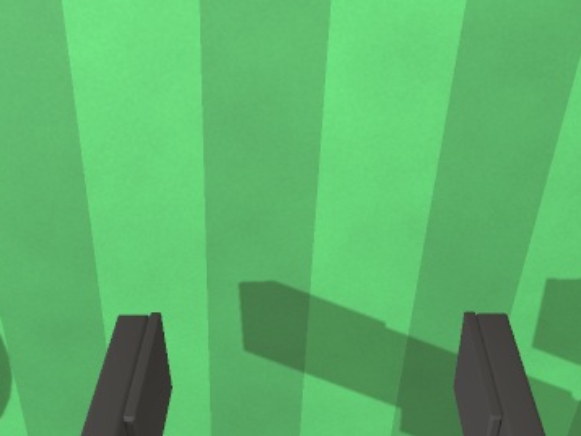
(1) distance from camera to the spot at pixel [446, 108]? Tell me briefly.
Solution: The spot at pixel [446, 108] sits about 146 mm away.
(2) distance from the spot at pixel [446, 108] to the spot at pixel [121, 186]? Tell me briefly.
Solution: Approximately 71 mm.
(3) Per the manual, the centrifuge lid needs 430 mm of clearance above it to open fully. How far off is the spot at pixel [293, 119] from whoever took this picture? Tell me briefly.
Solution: That's 148 mm.
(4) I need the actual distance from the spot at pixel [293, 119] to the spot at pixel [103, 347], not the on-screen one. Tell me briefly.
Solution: Approximately 81 mm.
